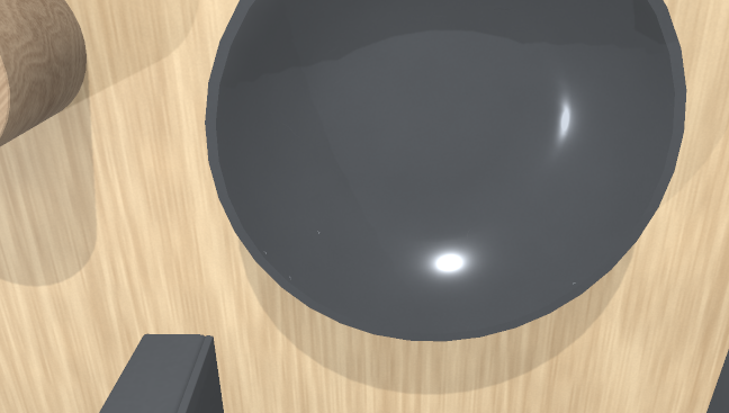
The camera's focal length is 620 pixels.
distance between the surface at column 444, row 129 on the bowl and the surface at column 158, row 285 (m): 0.121
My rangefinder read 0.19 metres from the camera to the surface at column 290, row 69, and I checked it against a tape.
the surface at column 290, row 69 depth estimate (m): 0.19
